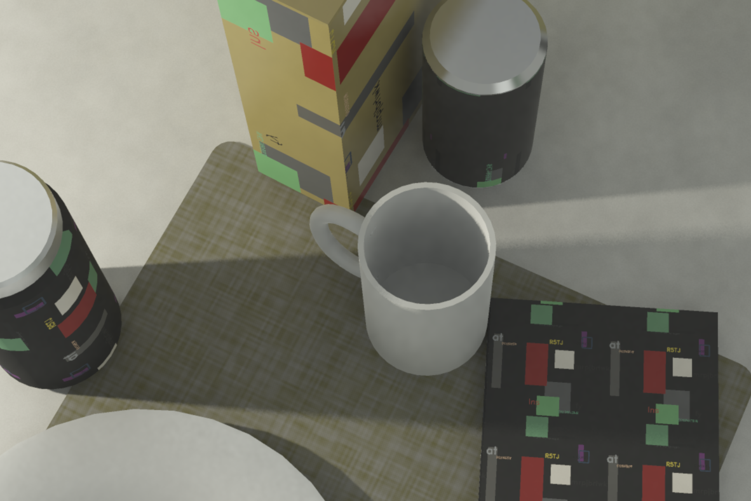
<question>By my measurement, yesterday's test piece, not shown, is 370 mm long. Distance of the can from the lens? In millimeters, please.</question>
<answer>752 mm</answer>
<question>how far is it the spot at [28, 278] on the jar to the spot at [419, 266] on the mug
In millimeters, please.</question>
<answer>240 mm</answer>
